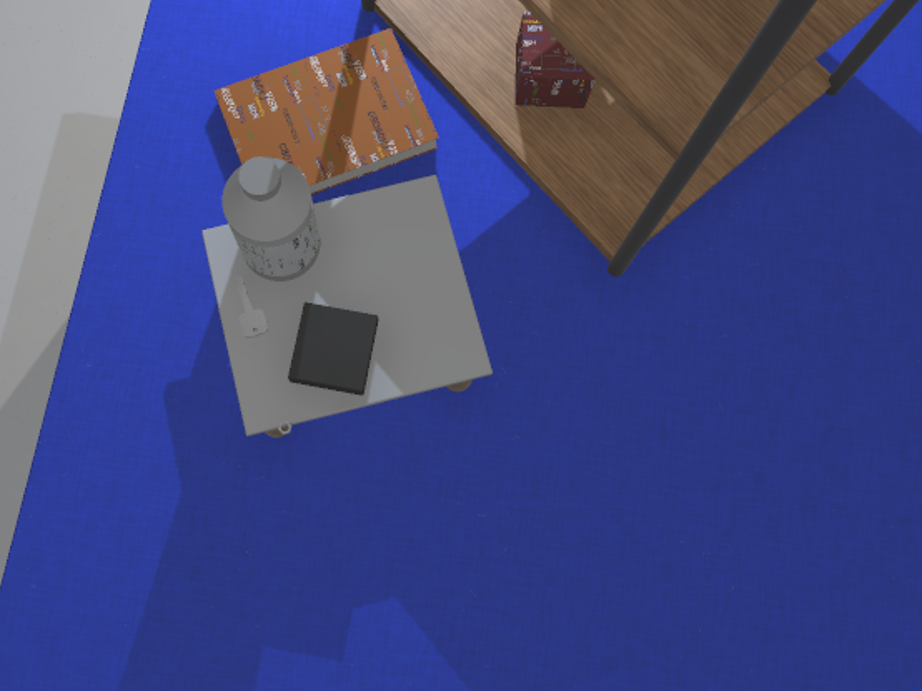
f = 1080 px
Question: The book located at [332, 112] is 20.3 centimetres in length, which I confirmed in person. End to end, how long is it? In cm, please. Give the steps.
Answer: True size ~ 20.3 cm, as given
There's nothing to calculate: the length is 20.3 cm.
